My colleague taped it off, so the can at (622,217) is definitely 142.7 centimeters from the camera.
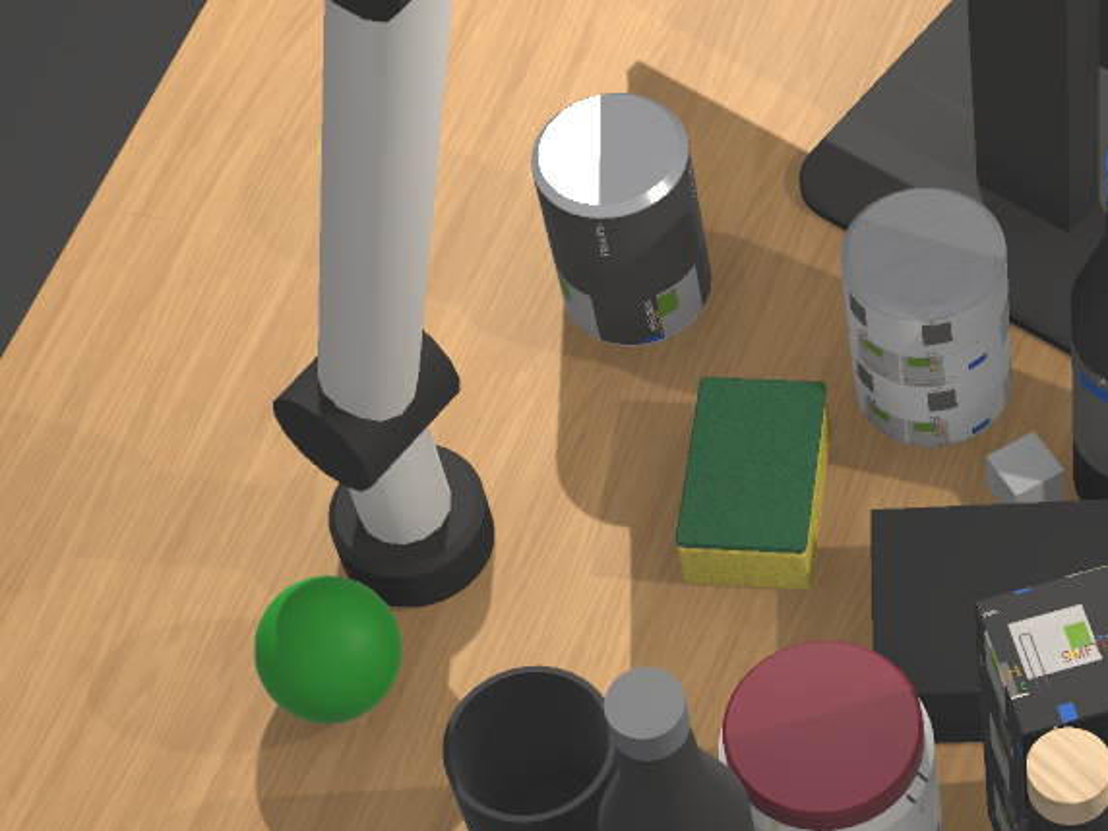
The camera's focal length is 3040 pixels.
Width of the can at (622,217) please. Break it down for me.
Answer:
Distance from the camera = 142.7 cm (as stated)
Edge pixels: (549, 234), (699, 204)
Apparent size = √((699 - 549)² + (234 - 204)²) = 153 px
Actual size = distance from the camera · apparent size / focal length = 142.7 · 153 / 3040 = 7.2 cm
